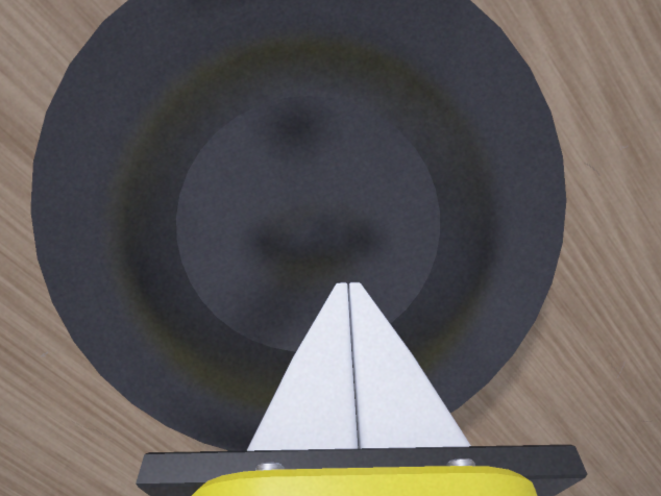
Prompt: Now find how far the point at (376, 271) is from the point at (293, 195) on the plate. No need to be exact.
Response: about 0.05 m

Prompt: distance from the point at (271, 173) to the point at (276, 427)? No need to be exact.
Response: about 0.1 m

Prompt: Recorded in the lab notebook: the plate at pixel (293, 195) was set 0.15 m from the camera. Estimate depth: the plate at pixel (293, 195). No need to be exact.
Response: 0.15 m

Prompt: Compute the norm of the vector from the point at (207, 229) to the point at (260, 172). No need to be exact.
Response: about 0.03 m

